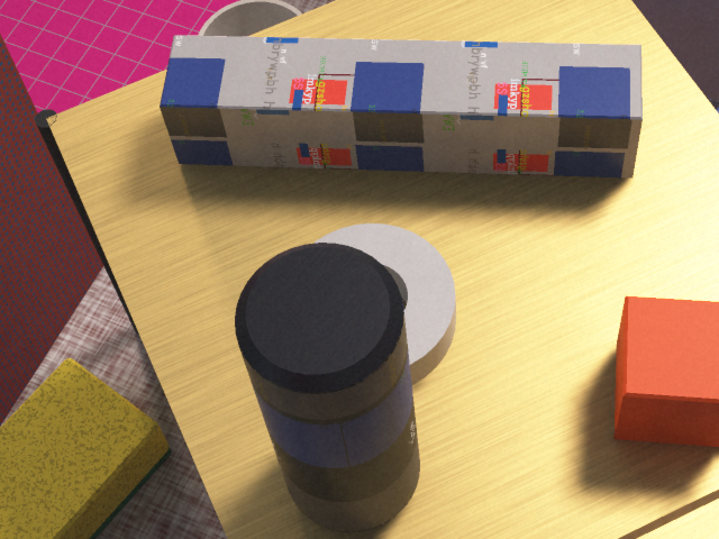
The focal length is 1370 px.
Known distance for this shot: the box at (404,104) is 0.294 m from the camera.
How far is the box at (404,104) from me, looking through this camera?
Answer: It's 0.294 m.
